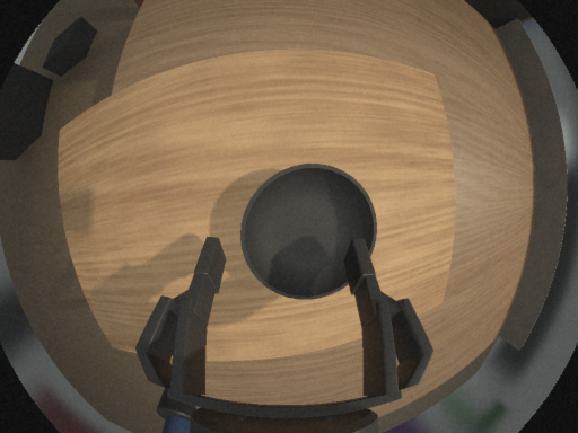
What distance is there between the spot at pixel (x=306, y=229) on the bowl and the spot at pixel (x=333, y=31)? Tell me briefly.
7.8 inches or so.

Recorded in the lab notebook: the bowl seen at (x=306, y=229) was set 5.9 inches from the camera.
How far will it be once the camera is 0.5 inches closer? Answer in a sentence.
That comes to 5.4 inches.

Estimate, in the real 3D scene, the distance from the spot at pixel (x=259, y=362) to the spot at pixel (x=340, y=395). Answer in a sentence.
I get 6.2 inches.

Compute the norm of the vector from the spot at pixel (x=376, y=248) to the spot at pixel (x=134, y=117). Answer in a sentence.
It comes to 9.9 inches.

